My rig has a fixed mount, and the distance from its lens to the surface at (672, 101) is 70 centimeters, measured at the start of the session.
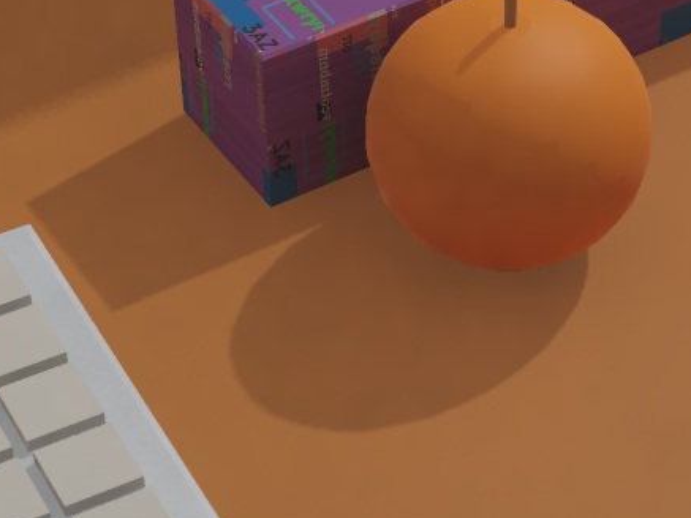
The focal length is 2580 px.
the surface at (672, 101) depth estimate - 70 centimeters
